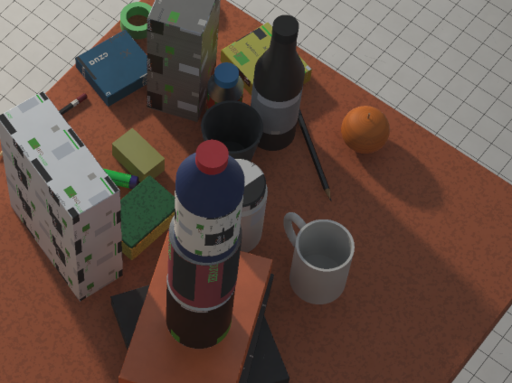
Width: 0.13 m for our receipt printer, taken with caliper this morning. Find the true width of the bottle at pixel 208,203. Around 0.06 m across.
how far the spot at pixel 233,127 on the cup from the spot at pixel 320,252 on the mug My estimate is 0.19 m.
